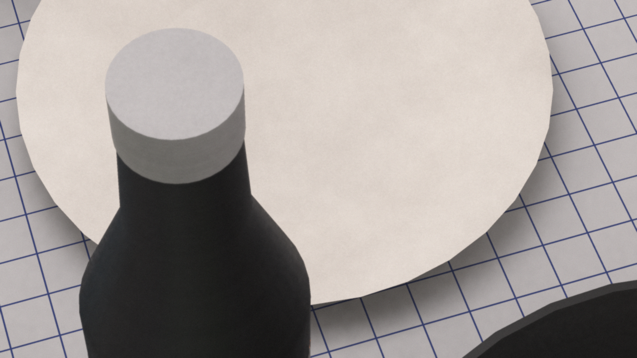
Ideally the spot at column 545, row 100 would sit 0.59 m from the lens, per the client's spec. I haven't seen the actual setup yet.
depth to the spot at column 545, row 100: 0.649 m.
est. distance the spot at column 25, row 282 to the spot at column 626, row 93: 0.232 m.
